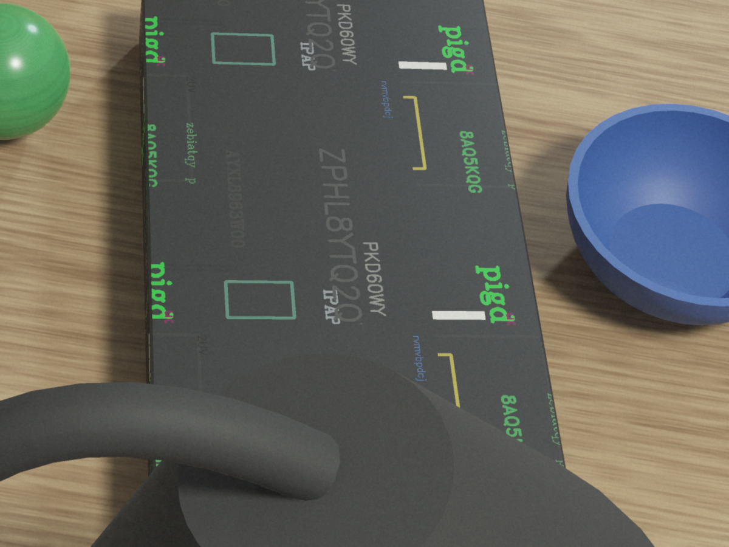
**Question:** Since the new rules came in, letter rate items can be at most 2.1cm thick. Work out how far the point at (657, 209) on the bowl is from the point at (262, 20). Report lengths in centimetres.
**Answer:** Approx. 14.3cm

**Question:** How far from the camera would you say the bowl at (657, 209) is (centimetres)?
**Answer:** Approx. 61.2cm

